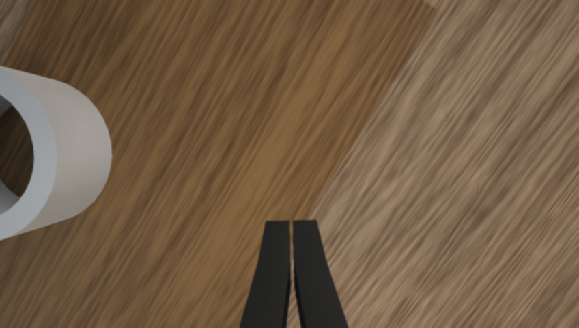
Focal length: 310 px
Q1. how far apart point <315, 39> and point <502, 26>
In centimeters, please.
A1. 12 centimeters

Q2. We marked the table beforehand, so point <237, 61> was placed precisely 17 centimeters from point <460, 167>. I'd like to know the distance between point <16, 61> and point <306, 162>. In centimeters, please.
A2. 22 centimeters

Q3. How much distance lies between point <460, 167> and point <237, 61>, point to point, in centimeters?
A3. 17 centimeters

